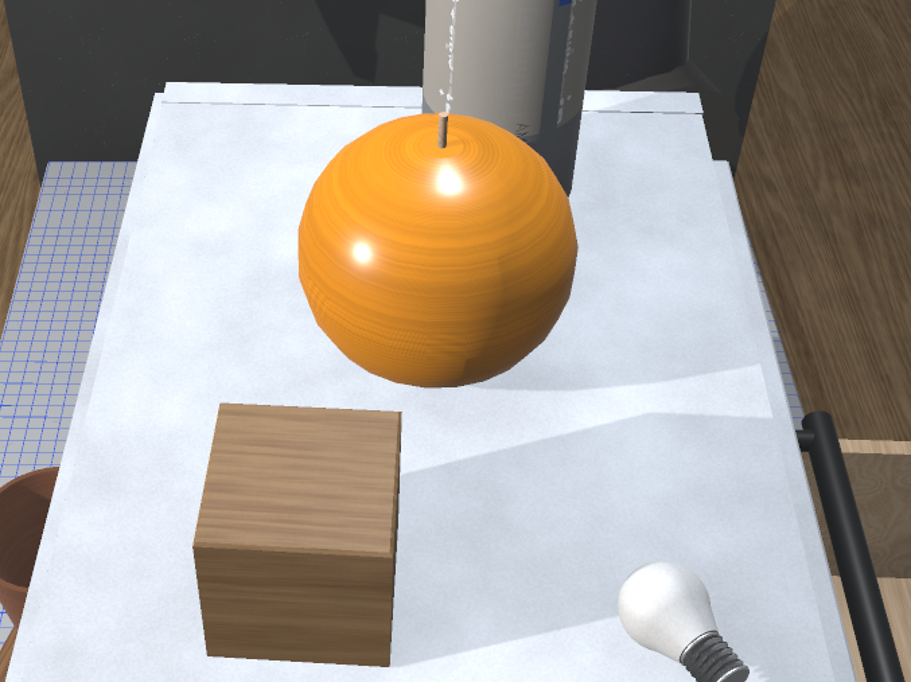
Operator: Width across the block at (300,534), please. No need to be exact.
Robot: About 5 cm
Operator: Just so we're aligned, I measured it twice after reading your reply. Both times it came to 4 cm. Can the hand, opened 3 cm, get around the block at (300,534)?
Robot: No
